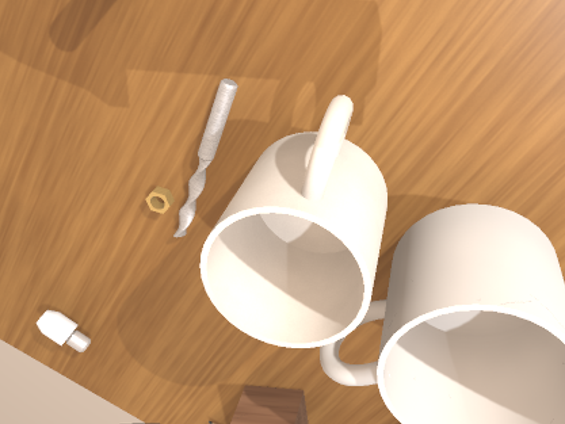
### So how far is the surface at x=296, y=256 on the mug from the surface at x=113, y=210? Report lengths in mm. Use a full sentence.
Measured point to point, the surface at x=296, y=256 on the mug and the surface at x=113, y=210 are 115 mm apart.

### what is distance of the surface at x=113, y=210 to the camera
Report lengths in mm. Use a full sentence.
Relative to the camera, the surface at x=113, y=210 sits at a depth of 354 mm.

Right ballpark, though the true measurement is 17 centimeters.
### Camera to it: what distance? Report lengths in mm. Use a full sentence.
In camera coordinates, the surface at x=113, y=210 has a depth of 170 mm.

